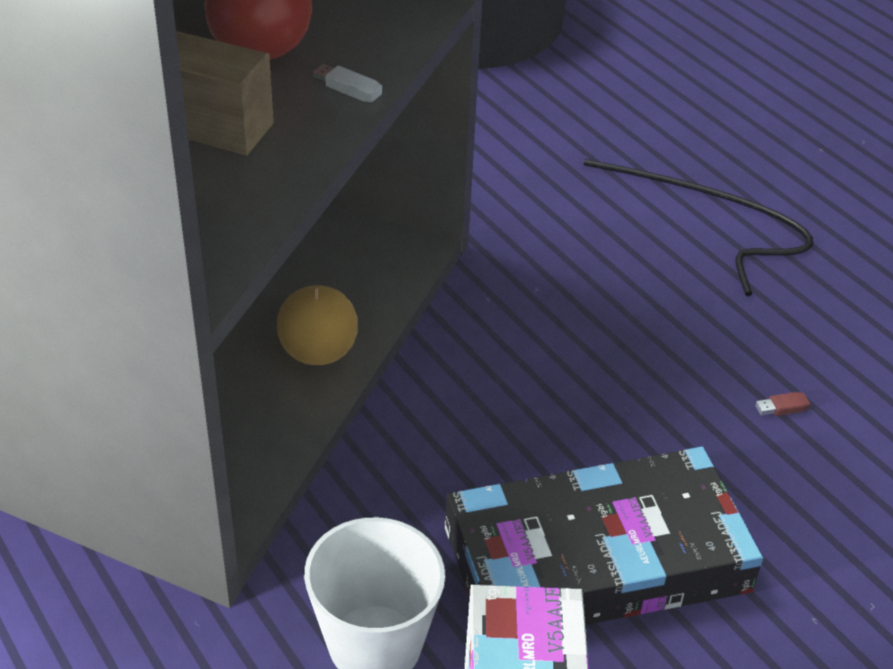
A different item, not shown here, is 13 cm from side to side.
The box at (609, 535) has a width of 10.7 cm.
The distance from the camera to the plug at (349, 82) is 97.9 cm.
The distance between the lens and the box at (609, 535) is 96.5 cm.
